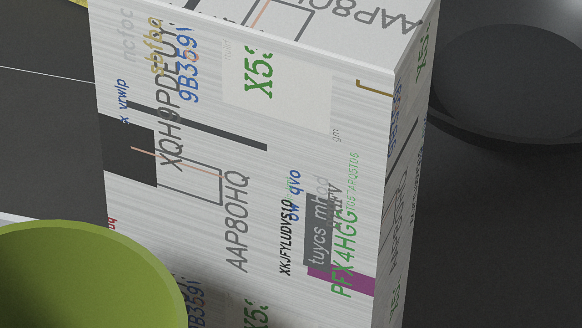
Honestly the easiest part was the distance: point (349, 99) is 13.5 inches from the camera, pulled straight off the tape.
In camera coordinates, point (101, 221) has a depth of 18.5 inches.
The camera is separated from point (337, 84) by 13.4 inches.
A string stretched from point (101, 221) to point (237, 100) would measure 5 inches.
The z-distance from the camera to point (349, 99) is 13.5 inches.
